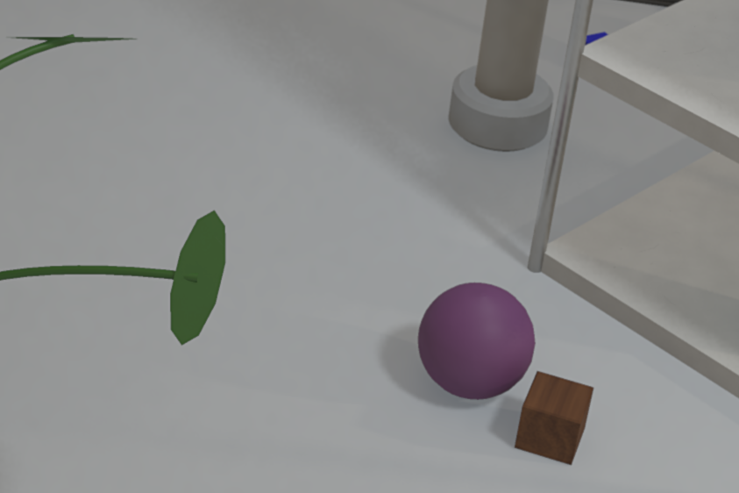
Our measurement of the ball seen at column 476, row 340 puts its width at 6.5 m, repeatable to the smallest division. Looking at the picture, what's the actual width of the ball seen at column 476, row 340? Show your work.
6.5 m can't be right, so I'll go by the picture.
Depth ≈ 93.9 cm
Edge pixels: (424, 367), (528, 314)
Apparent span = √((528 − 424)² + (367 − 314)²) = 117 px
Focal length ≈ 1670 px
Real span = depth × apparent span ÷ focal length = 93.9 × 117 ÷ 1670 = 6.6 cm
